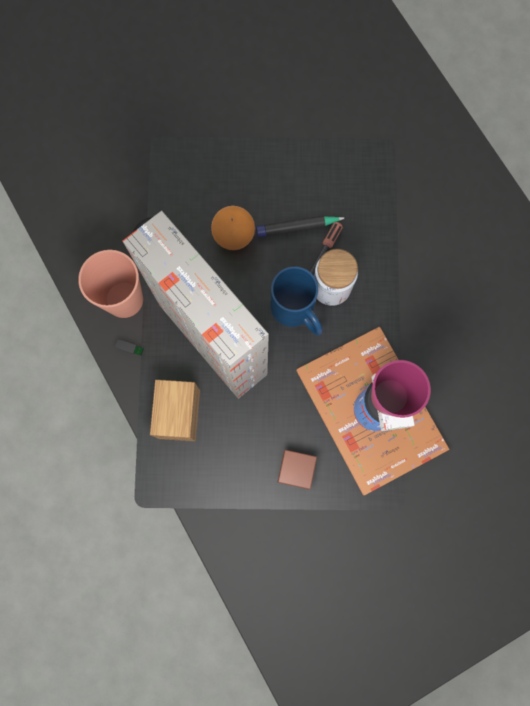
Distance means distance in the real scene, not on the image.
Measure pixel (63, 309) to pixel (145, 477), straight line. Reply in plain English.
It comes to 1124 mm.
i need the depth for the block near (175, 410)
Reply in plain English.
968 mm, roughly.
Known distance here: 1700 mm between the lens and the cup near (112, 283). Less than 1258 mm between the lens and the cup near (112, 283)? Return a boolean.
false
